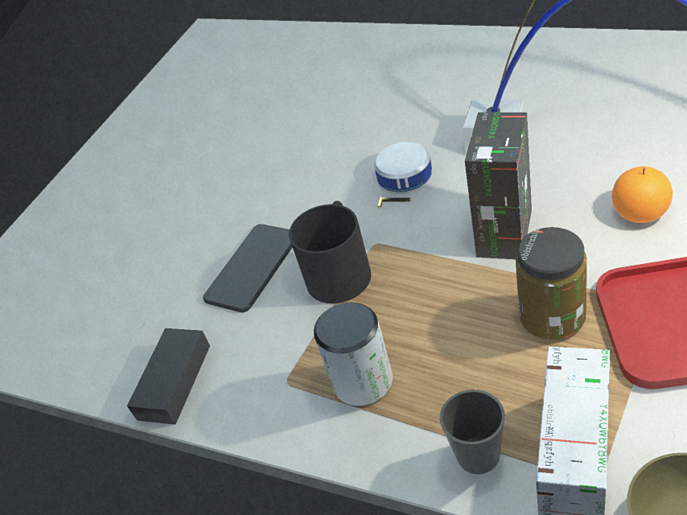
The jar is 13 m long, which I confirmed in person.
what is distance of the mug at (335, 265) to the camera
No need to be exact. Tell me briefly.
Looks like 103 cm.
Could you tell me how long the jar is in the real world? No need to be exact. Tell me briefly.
About 13 cm, going by the photo. Is 13 m a typo?
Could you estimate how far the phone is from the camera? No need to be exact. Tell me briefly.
Estimated at 115 cm.
